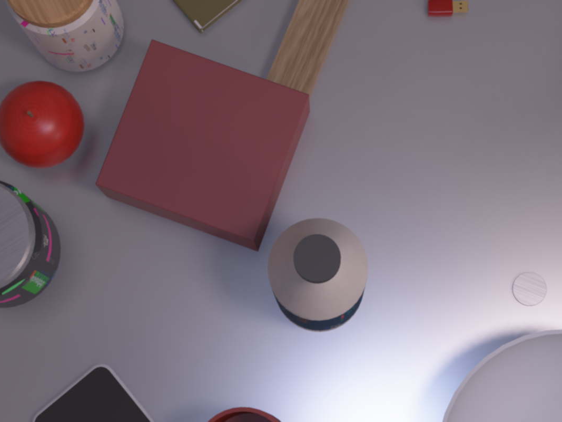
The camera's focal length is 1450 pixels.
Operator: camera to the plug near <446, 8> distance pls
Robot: 110.9cm
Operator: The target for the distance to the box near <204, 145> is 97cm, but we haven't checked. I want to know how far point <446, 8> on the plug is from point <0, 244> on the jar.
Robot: 38.2cm
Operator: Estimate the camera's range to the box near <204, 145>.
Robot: 105cm
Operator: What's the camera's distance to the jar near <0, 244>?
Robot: 100.3cm
